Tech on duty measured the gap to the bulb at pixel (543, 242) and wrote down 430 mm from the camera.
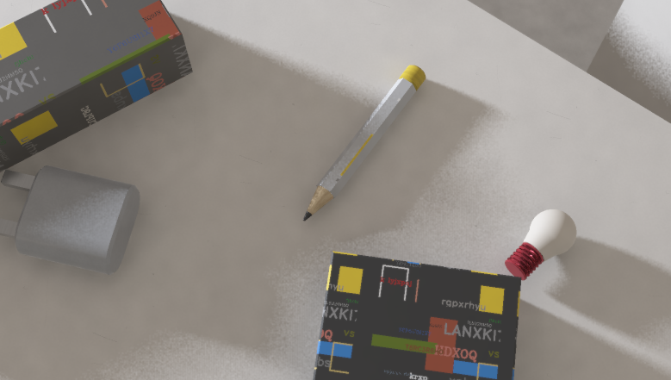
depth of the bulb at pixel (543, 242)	430 mm
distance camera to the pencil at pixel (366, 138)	456 mm
